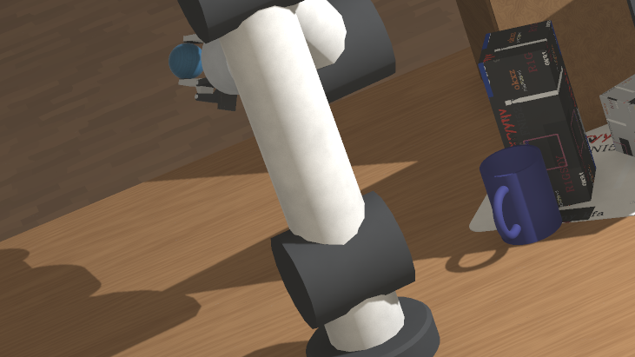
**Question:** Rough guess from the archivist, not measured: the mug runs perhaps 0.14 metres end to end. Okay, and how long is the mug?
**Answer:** 0.1 metres

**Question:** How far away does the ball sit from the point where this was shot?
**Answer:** 3.06 metres

